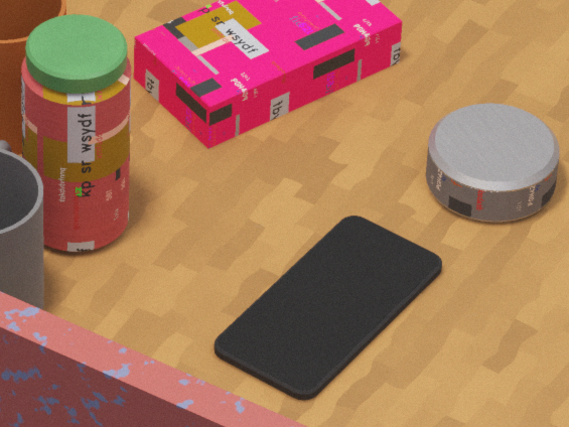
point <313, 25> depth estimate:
2.49m
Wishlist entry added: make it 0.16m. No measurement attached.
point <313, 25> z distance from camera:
2.49m
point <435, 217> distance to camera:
2.41m
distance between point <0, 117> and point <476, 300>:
0.33m
